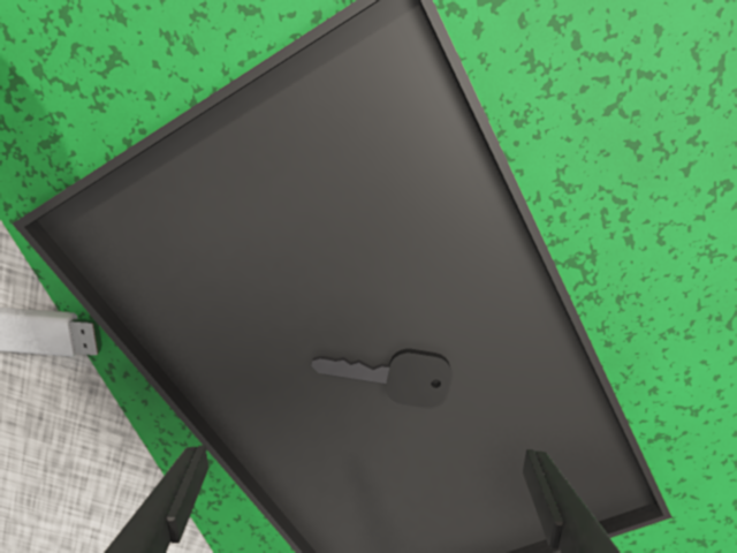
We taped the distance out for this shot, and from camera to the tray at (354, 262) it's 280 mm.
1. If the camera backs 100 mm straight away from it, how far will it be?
That would be 380 mm.
